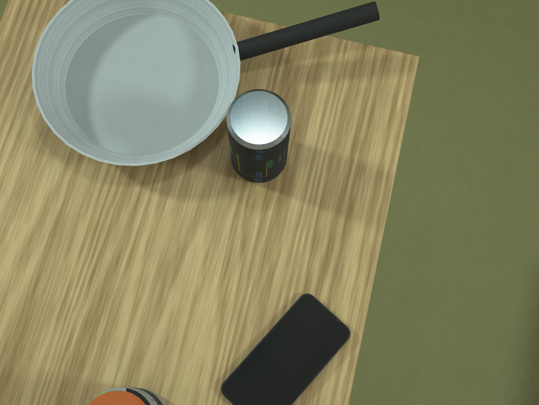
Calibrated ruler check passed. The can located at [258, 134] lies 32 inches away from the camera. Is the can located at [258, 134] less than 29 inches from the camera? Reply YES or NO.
NO.
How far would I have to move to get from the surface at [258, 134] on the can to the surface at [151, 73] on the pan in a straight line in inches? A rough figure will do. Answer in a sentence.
I get 10 inches.
